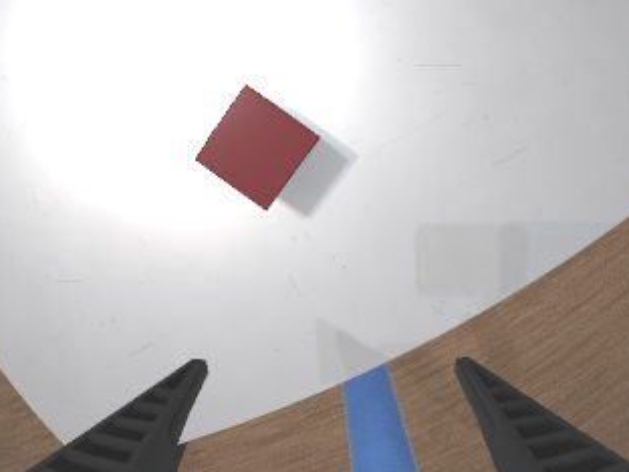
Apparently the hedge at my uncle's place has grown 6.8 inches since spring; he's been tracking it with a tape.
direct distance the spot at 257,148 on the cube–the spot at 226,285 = 4.2 inches.
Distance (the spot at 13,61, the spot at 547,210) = 16.4 inches.
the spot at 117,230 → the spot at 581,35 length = 14.3 inches.
